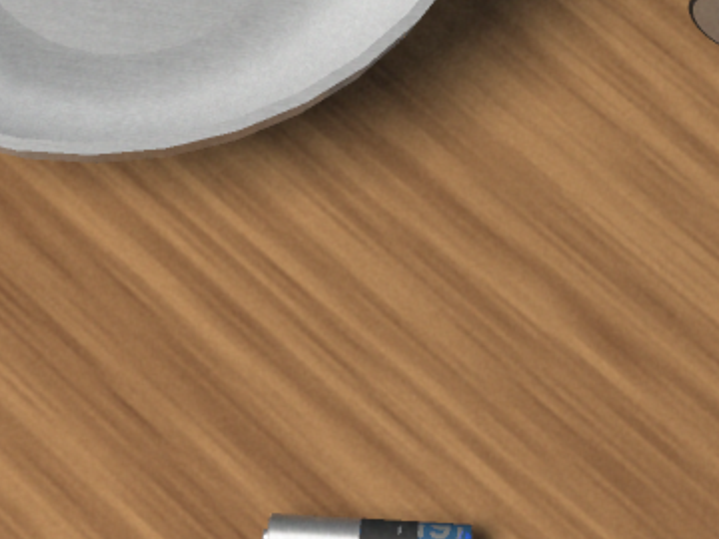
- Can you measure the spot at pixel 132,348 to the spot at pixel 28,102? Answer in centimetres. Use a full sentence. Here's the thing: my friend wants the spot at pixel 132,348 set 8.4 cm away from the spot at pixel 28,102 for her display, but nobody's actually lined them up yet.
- From the spot at pixel 132,348 to the spot at pixel 28,102 it is 6.4 cm.
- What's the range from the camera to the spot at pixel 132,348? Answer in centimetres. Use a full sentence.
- The camera sees the spot at pixel 132,348 at a depth of 67.8 cm.
